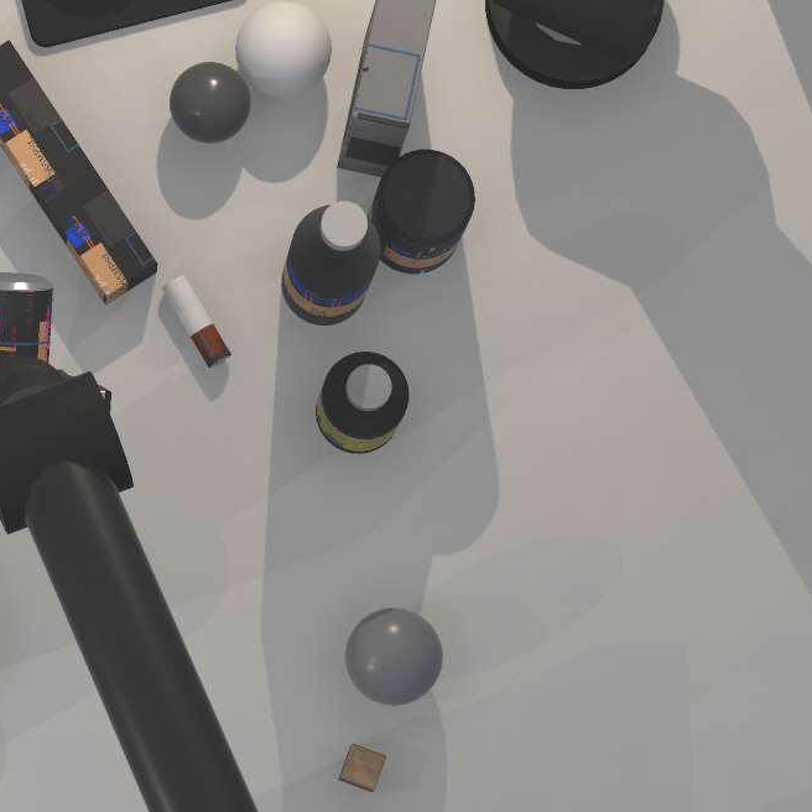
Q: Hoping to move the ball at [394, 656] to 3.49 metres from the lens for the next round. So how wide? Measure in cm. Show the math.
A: Depth ~ 340.2 cm
Edge pixels: (359, 622), (427, 690)
Size in the image = sqrt((427 - 359)**2 + (690 - 622)**2) = 96 px
Focal length ~ 5030 px
Physical size = depth * size in the image / focal length = 340.2 * 96 / 5030 = 6.5 cm
